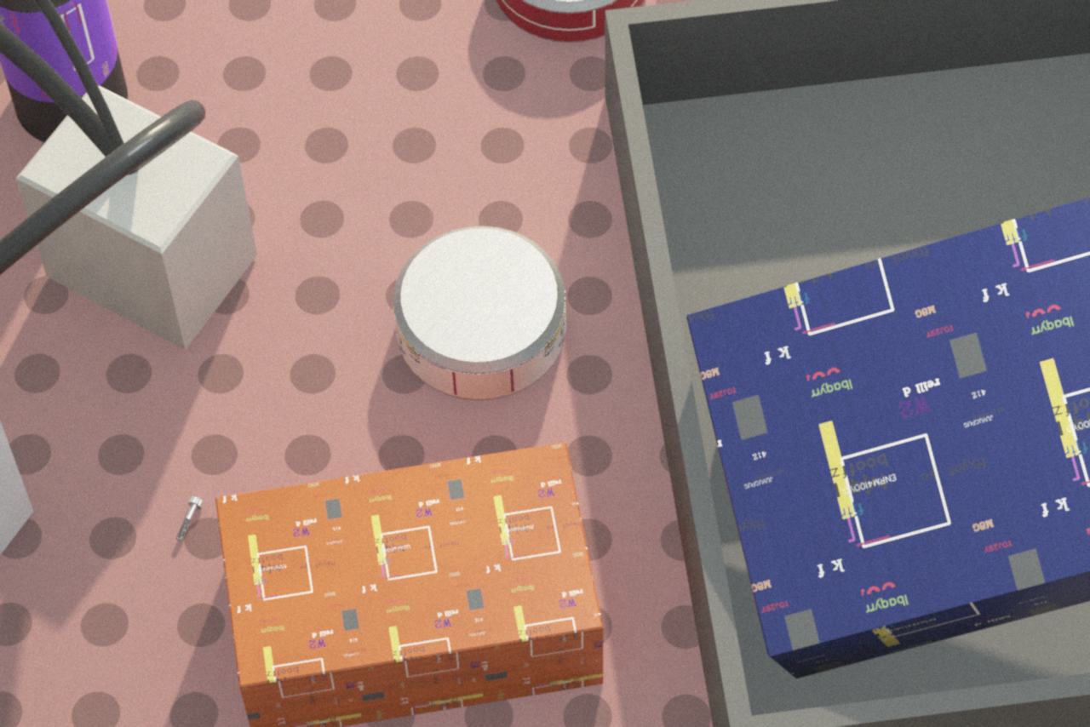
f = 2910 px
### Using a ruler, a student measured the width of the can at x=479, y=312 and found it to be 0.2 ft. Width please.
0.2 ft

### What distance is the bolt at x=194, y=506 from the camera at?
Approx. 3.4 ft

